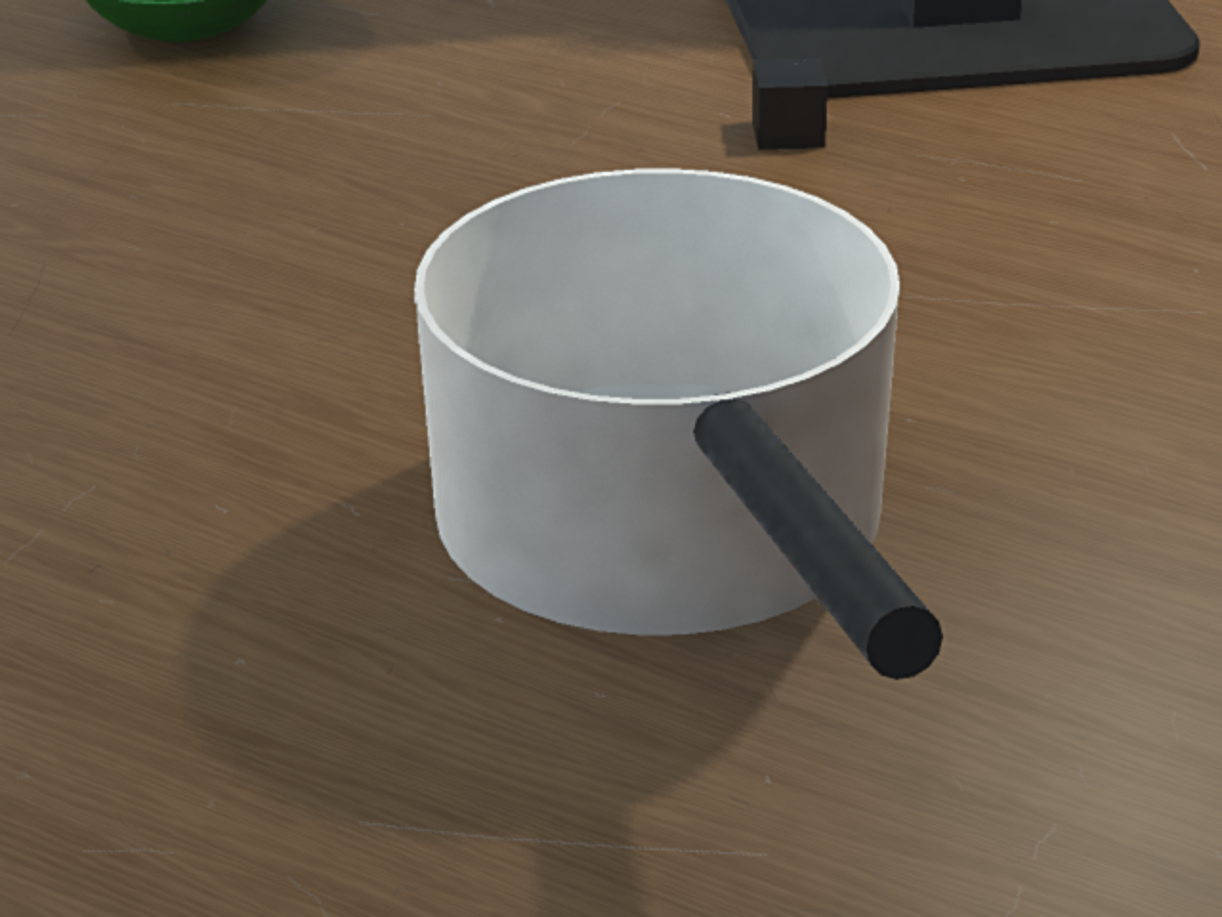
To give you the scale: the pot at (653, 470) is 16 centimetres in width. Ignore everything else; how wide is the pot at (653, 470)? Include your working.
True size = 16.0 cm, as given
No estimate is needed, so the answer is 16.0 cm.
